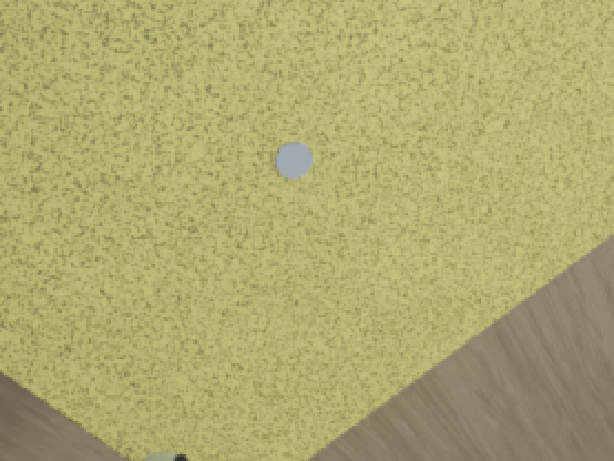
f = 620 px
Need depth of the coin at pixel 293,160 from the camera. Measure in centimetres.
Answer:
35.3cm
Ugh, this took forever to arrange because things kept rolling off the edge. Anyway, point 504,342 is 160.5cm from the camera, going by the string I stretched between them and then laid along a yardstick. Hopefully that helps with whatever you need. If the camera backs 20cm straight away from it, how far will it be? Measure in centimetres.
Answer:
180.5cm
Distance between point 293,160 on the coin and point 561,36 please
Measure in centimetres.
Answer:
17.8cm
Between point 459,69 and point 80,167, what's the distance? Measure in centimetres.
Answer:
21cm
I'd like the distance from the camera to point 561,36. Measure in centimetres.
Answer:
36.7cm
